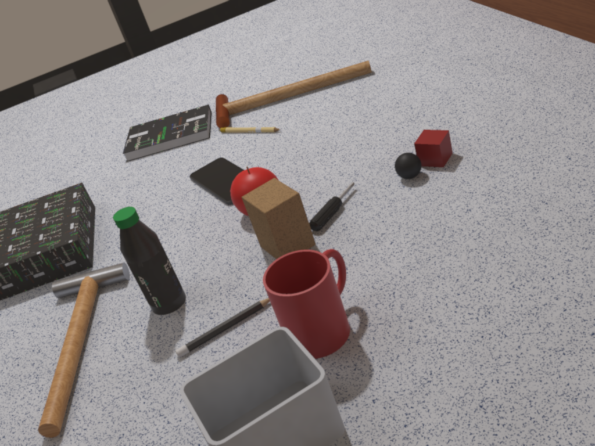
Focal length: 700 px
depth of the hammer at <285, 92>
138.3 cm
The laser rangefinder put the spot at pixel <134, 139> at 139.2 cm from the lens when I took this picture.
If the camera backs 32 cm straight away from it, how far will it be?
171.2 cm
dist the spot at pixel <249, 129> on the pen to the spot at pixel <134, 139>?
24.7 cm
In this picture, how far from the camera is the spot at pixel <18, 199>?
135.9 cm
